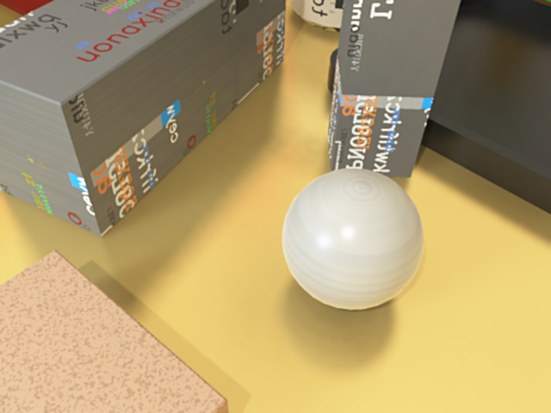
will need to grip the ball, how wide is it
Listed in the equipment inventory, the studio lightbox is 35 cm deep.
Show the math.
Depth: about 20.2 cm
Endpoints: (303, 189), (403, 288)
Apparent span = sqrt((403 - 303)^2 + (288 - 189)^2) = 141 px
Focal length: about 530 px
True span = depth * apparent span / focal length = 20.2 * 141 / 530 = 5.4 cm
